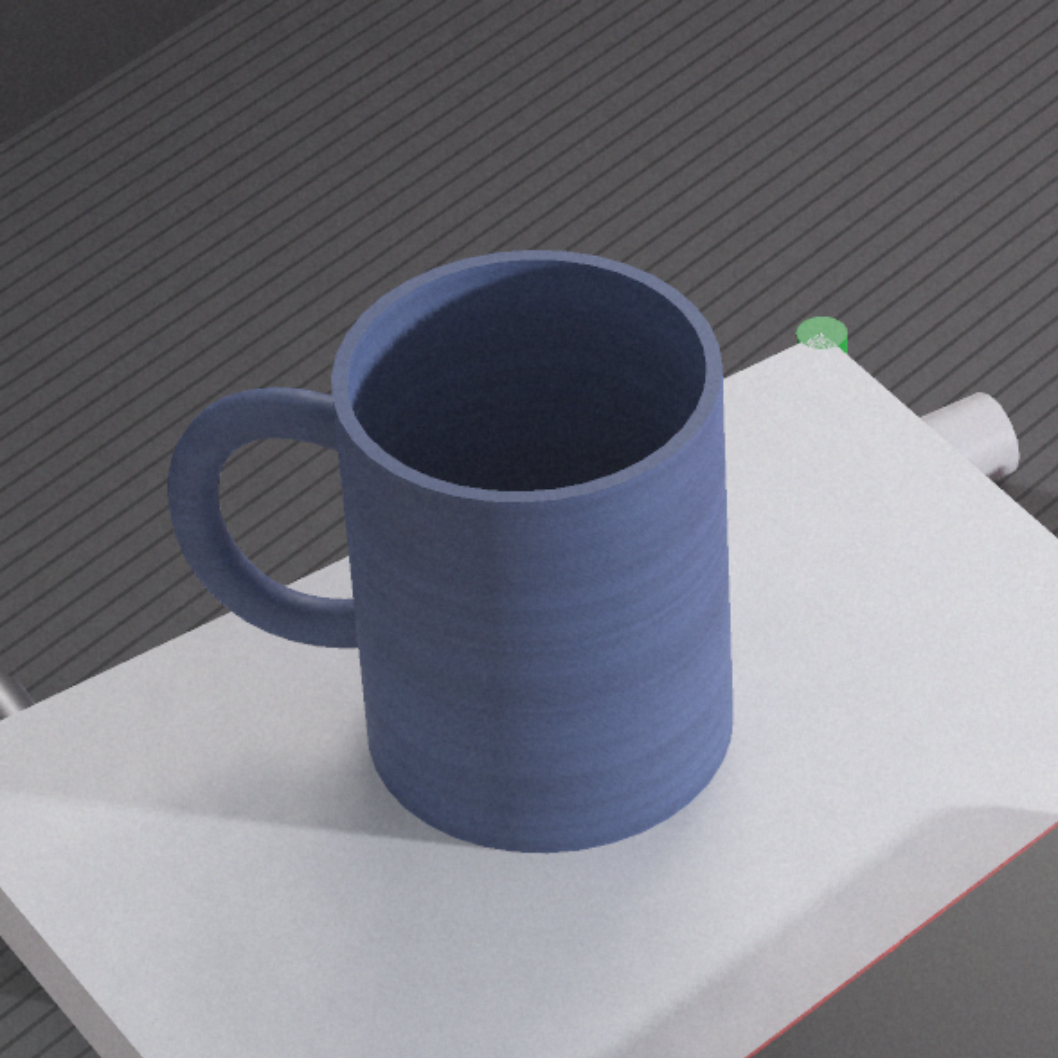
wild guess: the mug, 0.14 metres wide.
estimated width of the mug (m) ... 0.109
